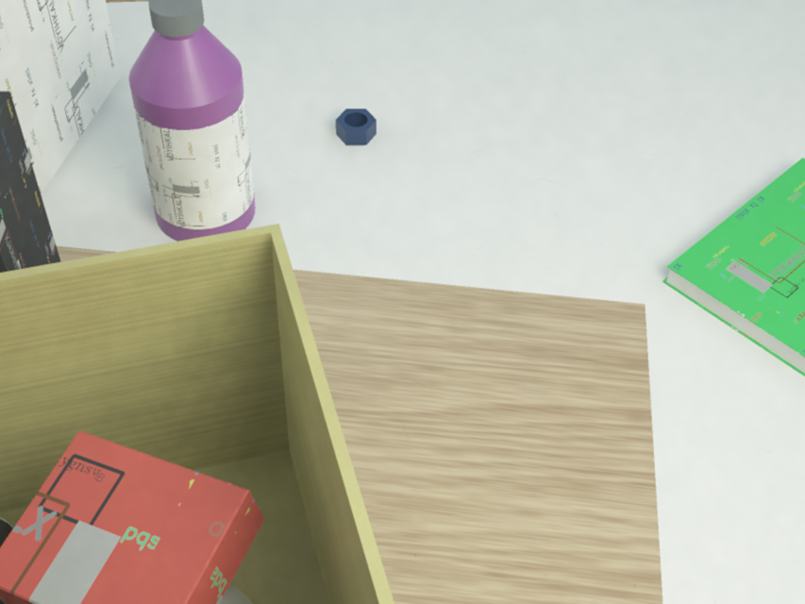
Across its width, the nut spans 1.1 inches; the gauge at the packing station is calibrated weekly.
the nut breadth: 1.1 inches
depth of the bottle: 24.3 inches
